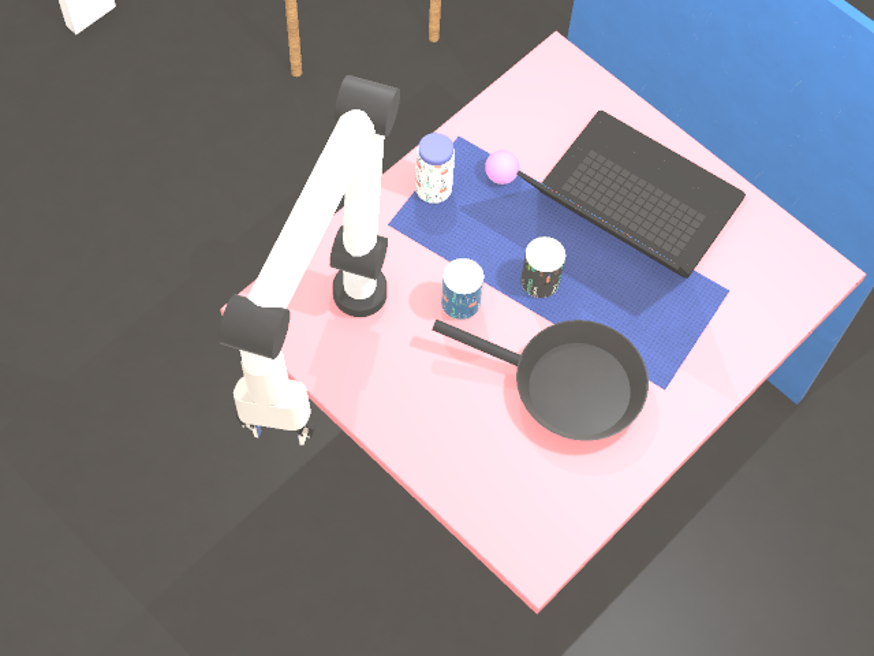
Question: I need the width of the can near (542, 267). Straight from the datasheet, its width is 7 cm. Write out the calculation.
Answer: Real size: about 7.0 cm (given)
So the width is 7.0 cm.
